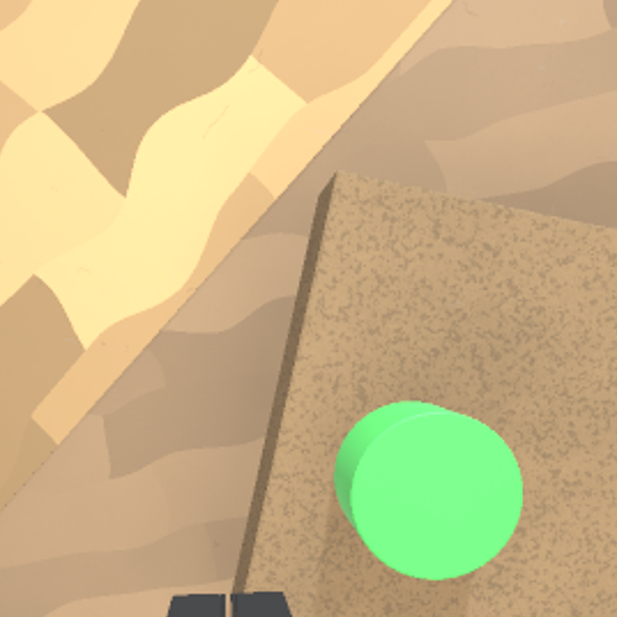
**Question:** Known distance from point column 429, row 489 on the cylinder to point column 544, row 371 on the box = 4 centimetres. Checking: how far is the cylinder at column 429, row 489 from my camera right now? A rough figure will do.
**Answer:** Approximately 12 centimetres.

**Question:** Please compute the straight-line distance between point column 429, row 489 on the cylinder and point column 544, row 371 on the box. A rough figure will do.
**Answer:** 4 centimetres.

